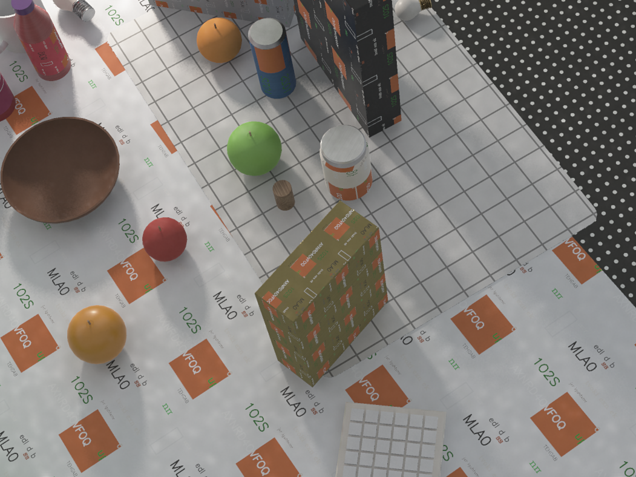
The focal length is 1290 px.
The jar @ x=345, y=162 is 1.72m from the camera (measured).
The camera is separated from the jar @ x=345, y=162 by 1.72m.
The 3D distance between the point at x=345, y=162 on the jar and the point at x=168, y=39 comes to 0.42m.
